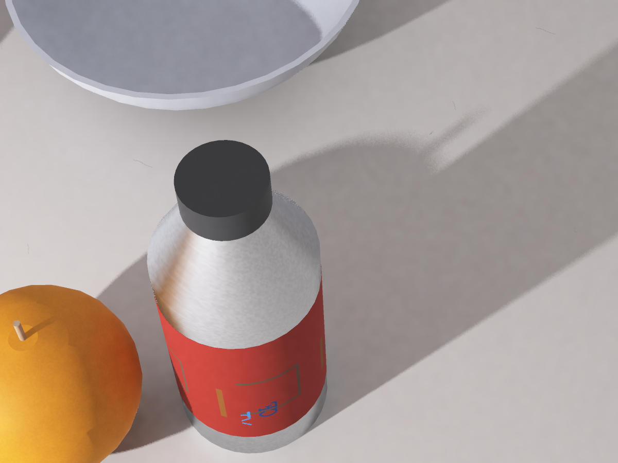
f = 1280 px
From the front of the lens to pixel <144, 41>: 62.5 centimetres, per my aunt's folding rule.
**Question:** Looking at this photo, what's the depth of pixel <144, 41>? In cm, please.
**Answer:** 62.5 centimetres

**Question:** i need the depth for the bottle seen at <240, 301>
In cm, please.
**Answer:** 41.9 centimetres

